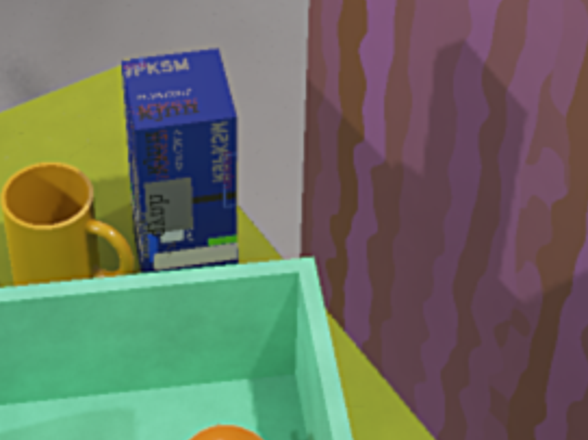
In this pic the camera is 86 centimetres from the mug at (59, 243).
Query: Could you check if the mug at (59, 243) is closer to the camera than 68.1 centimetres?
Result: No
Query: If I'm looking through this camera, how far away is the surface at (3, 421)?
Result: Approximately 84.4 centimetres
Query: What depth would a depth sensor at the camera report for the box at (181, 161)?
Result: Approximately 82.3 centimetres
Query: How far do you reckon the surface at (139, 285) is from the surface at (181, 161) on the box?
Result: Approximately 7 centimetres
